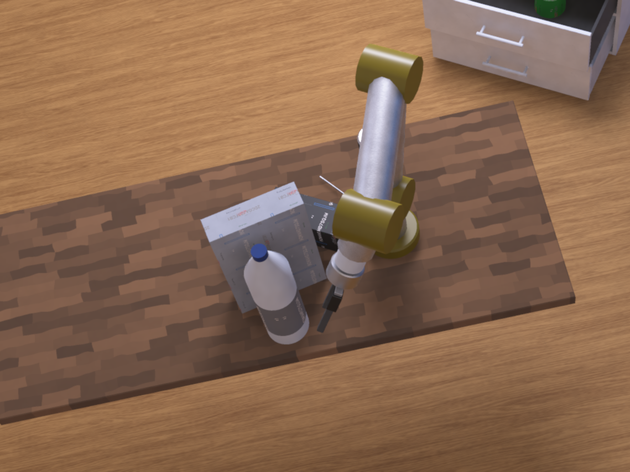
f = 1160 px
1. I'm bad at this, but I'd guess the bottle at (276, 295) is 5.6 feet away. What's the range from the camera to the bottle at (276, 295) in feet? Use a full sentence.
The distance from the camera to the bottle at (276, 295) is 7.1 feet.
